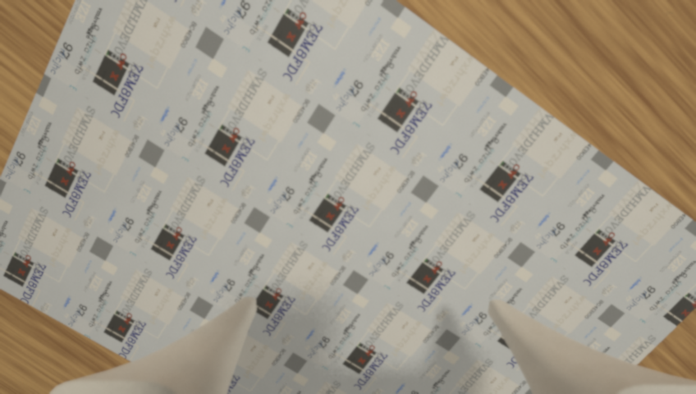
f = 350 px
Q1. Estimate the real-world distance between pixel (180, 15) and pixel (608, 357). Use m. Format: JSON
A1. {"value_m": 0.179}

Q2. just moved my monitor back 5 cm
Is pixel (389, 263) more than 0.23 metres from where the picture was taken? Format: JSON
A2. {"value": false}

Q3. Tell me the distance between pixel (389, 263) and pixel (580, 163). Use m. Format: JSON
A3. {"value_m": 0.092}

